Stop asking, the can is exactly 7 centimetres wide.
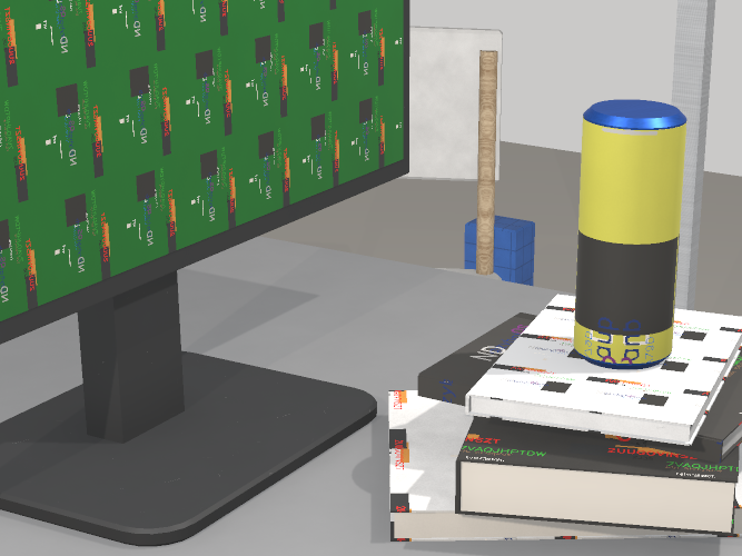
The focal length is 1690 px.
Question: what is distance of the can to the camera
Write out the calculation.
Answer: True size = 7.0 cm (as stated)
Edge pixels: (579, 231), (679, 237)
Size in the image = √((679 - 579)² + (237 - 231)²) = 100 px
Depth = focal length · true size / size in the image = 1690 · 7.0 / 100 = 118.3 cm
